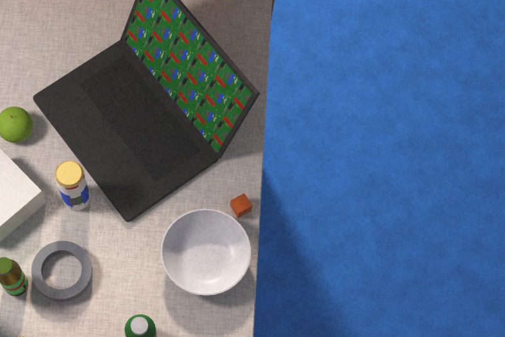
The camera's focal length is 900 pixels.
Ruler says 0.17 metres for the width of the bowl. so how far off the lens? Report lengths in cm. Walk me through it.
Actual span ~ 17.0 cm (given)
Opposite edges: (174, 282), (236, 221)
Span in the image = sqrt((236 - 174)**2 + (282 - 221)**2) = 87 px
Distance from the camera = focal length * actual span / span in the image = 900 * 17.0 / 87 = 175.9 cm
